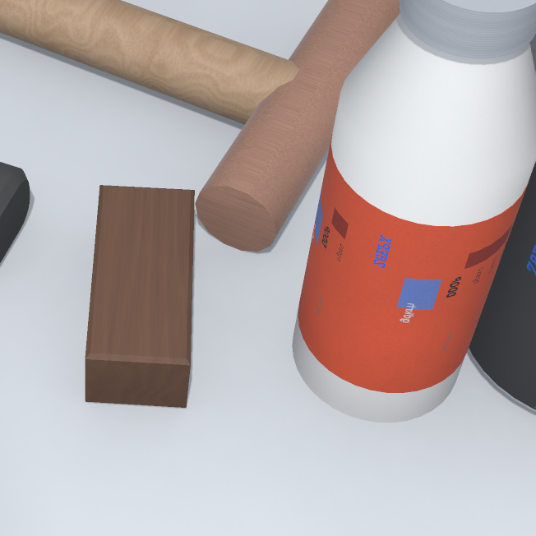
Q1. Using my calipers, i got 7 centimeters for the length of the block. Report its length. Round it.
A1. 7 centimeters

